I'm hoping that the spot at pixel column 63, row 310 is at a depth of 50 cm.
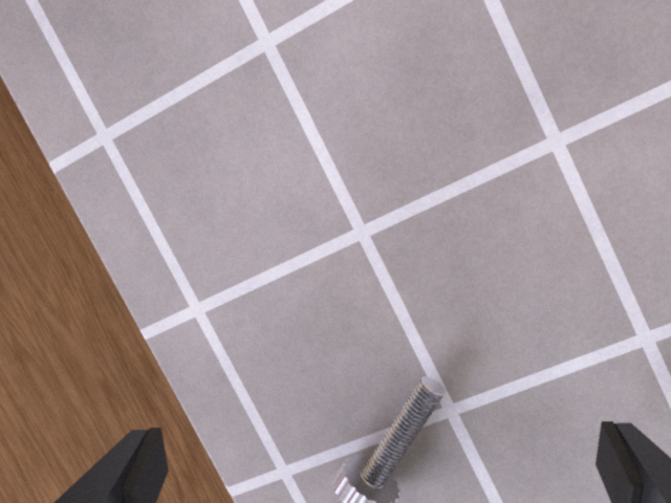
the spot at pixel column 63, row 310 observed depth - 61 cm
